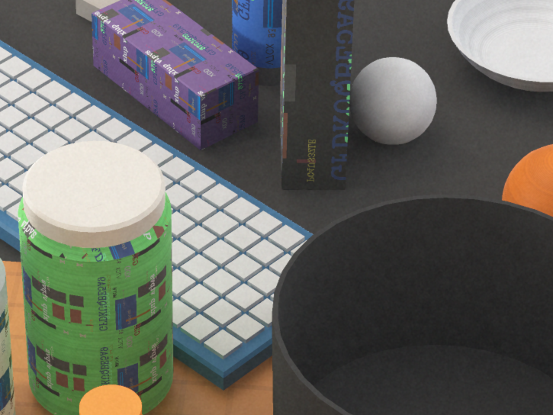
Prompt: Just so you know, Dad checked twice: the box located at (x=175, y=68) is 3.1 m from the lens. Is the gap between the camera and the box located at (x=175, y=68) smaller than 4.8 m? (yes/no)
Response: Yes.

